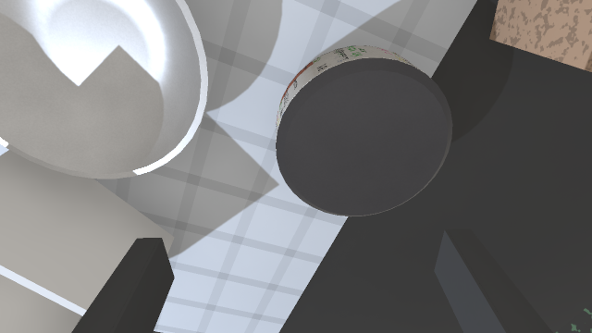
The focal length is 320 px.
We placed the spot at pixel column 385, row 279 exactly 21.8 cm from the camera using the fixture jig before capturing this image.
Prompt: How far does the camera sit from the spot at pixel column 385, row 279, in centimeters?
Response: 21.8

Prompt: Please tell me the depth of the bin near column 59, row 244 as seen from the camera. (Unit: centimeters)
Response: 13.4

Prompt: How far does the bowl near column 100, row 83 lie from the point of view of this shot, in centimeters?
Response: 13.8

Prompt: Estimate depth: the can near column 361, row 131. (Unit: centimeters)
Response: 12.6

